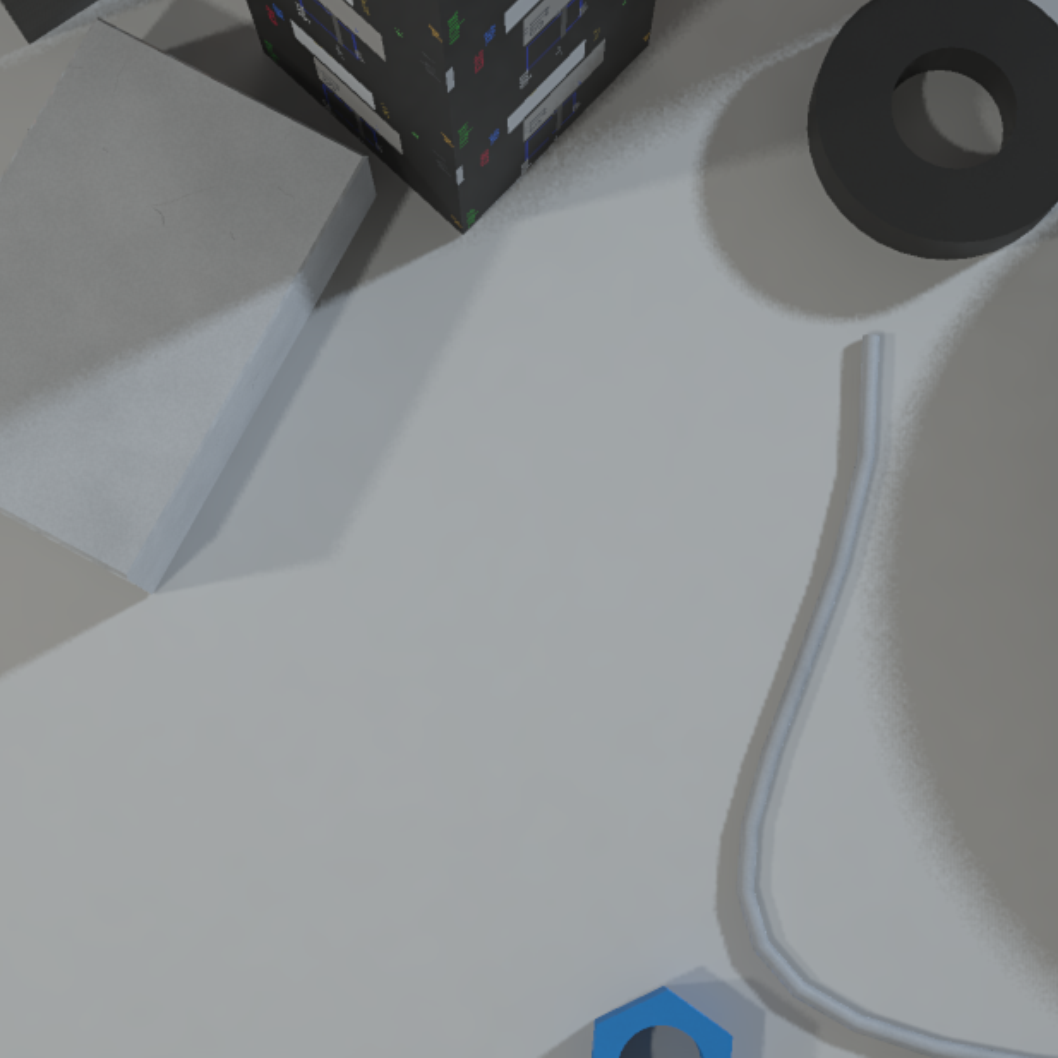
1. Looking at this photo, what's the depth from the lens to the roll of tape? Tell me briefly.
Estimated at 24.2 inches.
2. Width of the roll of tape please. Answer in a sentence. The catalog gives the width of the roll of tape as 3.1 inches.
It's 3.1 inches, as stated.
